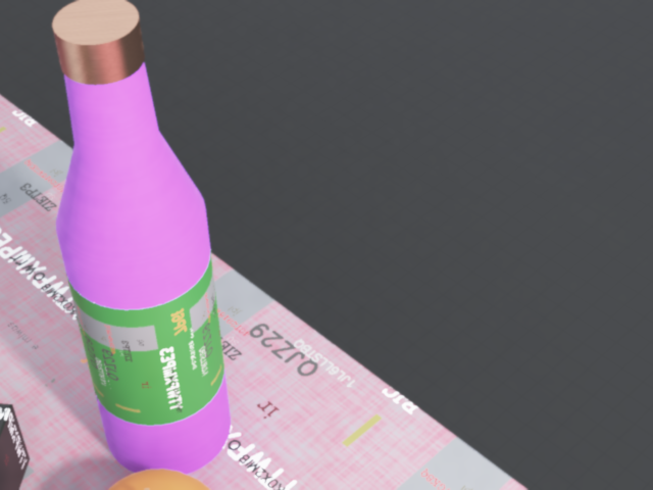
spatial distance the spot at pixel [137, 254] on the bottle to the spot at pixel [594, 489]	45 in
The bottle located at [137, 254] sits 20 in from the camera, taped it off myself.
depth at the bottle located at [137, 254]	20 in
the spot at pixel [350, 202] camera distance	81 in
